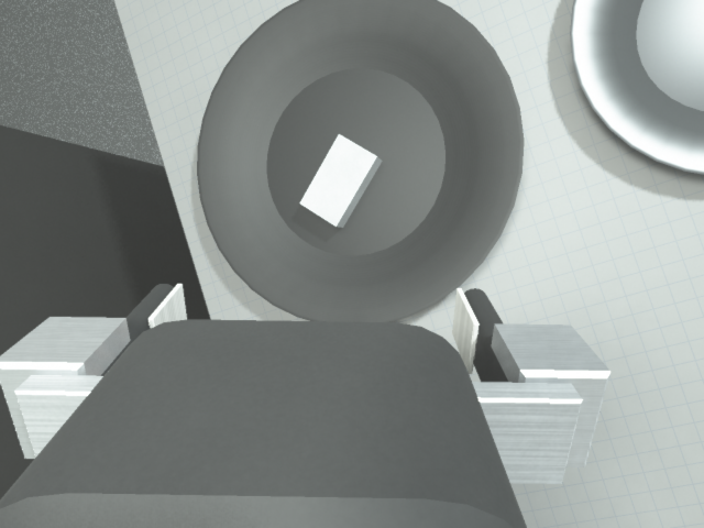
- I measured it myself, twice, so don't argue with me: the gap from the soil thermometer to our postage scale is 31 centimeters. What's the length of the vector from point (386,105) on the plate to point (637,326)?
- 25 centimeters
